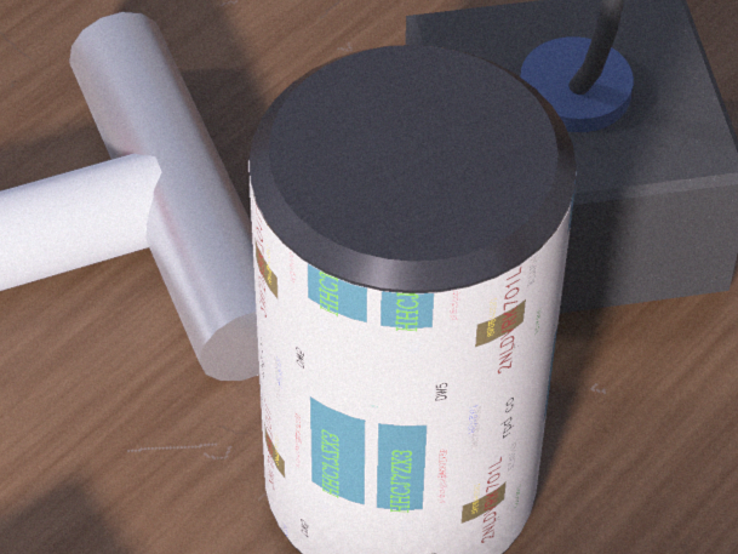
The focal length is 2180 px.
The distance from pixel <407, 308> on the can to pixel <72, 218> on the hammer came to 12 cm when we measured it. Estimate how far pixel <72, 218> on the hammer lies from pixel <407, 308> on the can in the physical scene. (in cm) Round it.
12 cm
